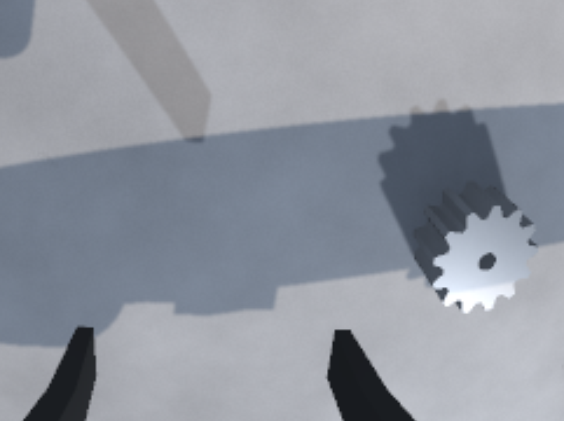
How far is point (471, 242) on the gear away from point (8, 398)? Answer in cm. 19.5 cm
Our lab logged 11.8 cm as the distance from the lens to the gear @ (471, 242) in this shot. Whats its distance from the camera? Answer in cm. It's 11.8 cm away.
